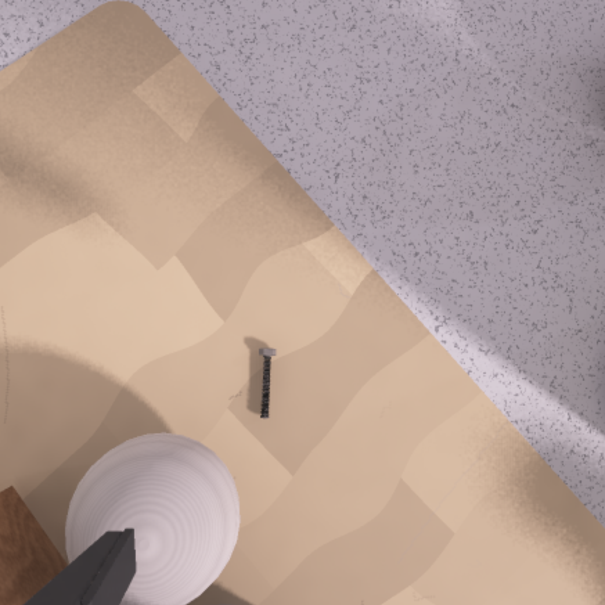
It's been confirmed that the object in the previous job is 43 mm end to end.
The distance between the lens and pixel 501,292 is 193 mm.
